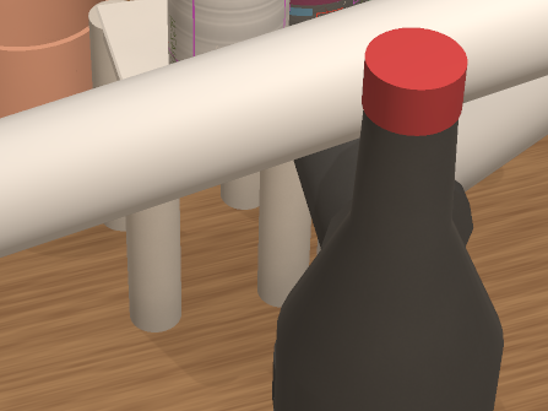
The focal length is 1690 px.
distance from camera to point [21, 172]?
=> approx. 59.3 cm
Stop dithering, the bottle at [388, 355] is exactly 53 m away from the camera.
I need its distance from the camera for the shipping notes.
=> About 52.9 cm, going by the photo. Is 53 m a typo?
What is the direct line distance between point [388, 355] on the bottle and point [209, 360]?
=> approx. 28.5 cm
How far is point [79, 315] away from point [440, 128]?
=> approx. 37.3 cm
